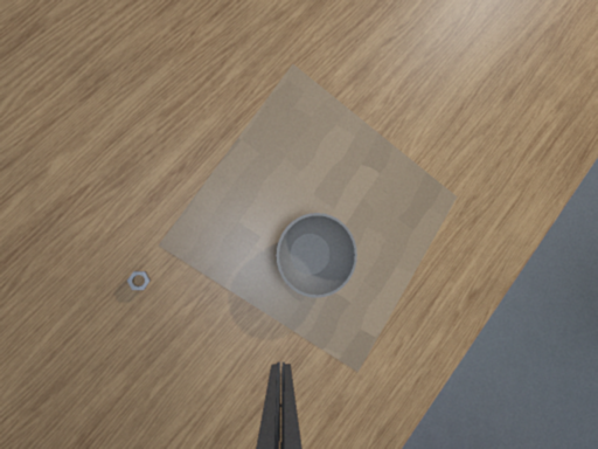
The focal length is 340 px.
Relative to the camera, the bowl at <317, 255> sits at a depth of 17 in.
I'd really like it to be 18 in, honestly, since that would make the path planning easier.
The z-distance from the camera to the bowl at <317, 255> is 17 in.
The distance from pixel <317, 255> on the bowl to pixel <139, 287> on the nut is 8 in.
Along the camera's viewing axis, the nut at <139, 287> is 14 in out.
